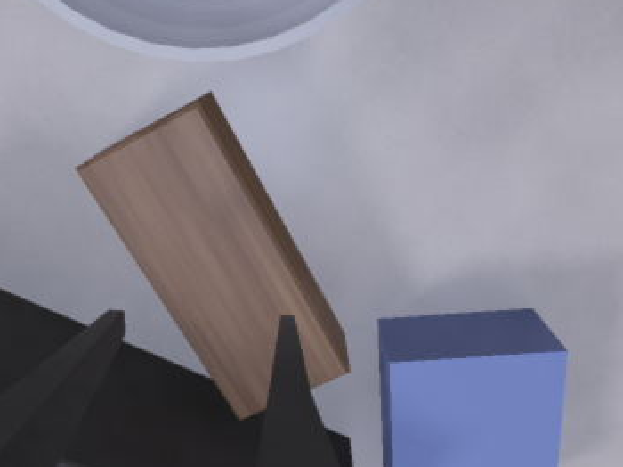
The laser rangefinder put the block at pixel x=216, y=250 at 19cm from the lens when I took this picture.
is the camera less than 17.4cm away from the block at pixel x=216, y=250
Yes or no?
No.
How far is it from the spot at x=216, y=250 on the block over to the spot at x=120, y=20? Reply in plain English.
The vector from the spot at x=216, y=250 on the block to the spot at x=120, y=20 has a length of 7.3cm.
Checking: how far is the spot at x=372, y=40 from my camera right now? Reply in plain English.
Relative to the camera, the spot at x=372, y=40 sits at a depth of 19.9cm.
